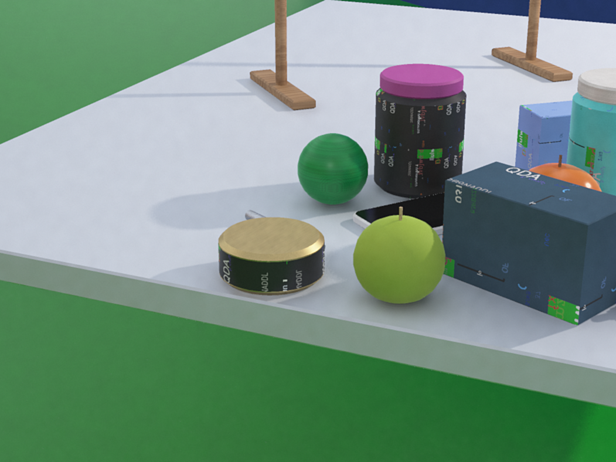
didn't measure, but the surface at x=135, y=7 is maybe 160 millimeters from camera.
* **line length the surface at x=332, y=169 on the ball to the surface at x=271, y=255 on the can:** 180 millimeters
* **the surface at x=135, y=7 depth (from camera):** 5053 millimeters
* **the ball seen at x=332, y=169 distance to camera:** 1005 millimeters
